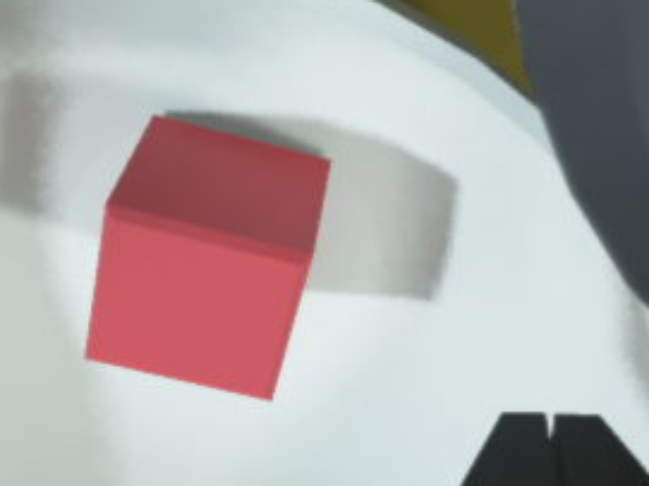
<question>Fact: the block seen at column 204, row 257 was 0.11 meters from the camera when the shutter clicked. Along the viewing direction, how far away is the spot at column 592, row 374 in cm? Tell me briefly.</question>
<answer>It's 12 centimetres away.</answer>
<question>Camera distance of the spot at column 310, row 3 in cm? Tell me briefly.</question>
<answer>That's 8.1 centimetres.</answer>
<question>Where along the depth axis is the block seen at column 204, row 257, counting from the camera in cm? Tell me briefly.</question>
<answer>It's 11 centimetres away.</answer>
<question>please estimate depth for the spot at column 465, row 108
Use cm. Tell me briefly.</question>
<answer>10.9 centimetres.</answer>
